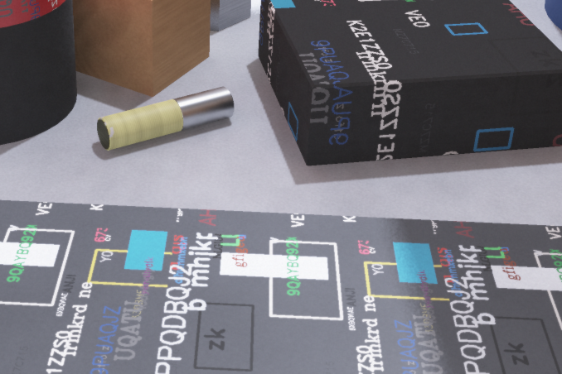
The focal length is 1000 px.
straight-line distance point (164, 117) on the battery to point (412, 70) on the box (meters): 0.08
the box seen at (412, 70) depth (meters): 0.3
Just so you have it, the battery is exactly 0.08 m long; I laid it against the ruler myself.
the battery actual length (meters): 0.08
